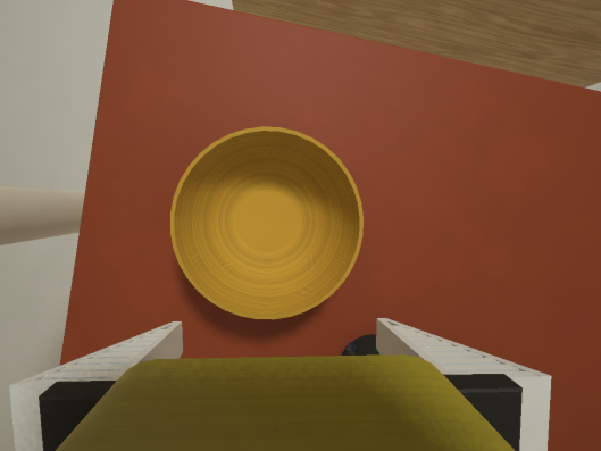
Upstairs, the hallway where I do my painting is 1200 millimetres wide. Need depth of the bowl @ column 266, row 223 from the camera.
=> The bowl @ column 266, row 223 has a depth from the camera of 282 millimetres.
